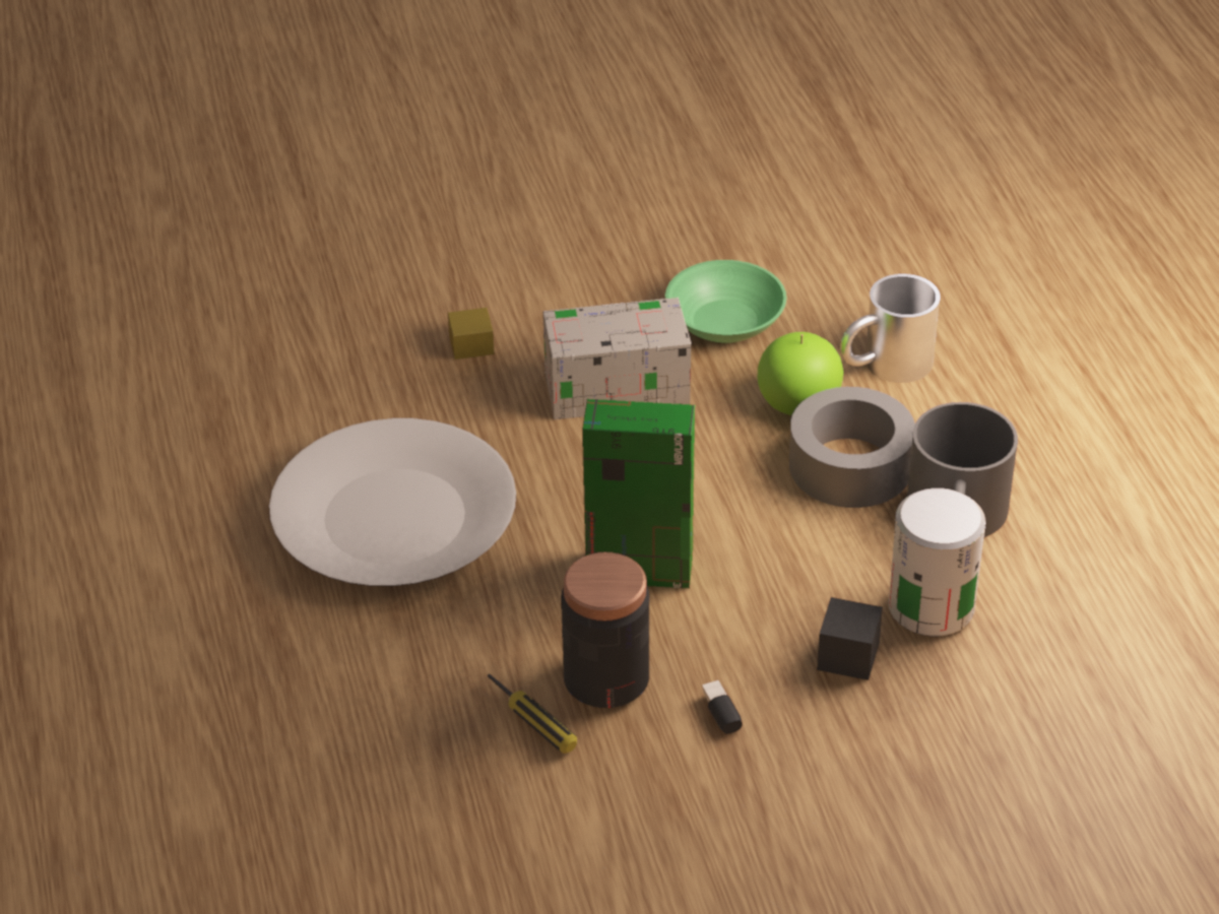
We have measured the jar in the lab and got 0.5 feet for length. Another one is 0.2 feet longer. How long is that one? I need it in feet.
0.7
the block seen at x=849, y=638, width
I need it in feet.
0.2
